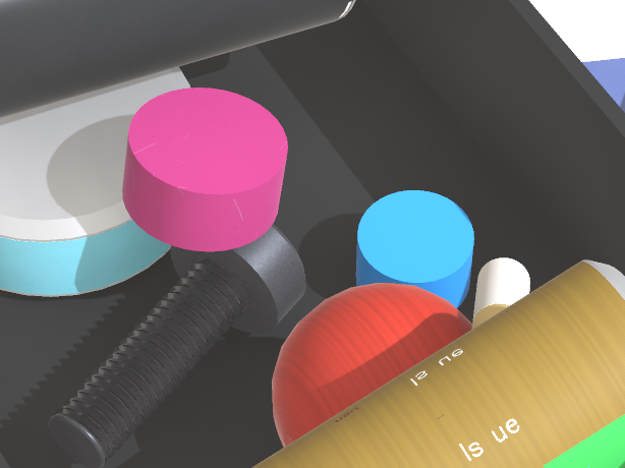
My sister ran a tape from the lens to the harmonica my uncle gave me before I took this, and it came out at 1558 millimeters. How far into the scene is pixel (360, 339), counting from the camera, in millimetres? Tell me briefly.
About 679 millimeters from the camera.
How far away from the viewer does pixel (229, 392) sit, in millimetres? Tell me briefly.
Approximately 744 millimeters.
